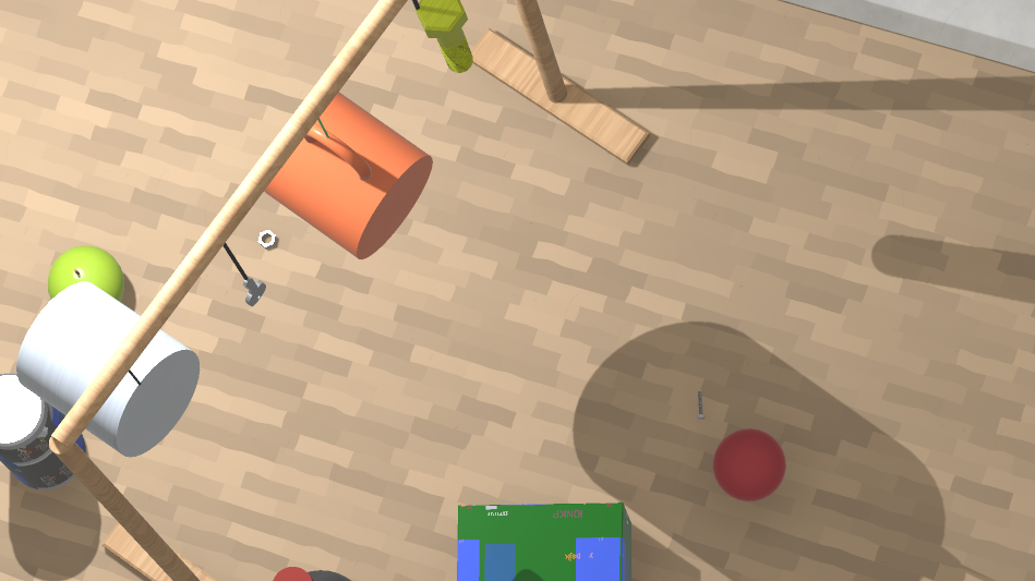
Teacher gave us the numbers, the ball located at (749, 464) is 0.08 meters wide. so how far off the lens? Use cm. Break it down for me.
Actual size ≈ 8.0 cm (given)
Endpoints: (712, 464), (785, 464)
Size in the image = 785 − 712 = 73 px
Focal length ≈ 4120 px
Distance from the camera = focal length × actual size ÷ size in the image = 4120 × 8.0 ÷ 73 = 451.5 cm
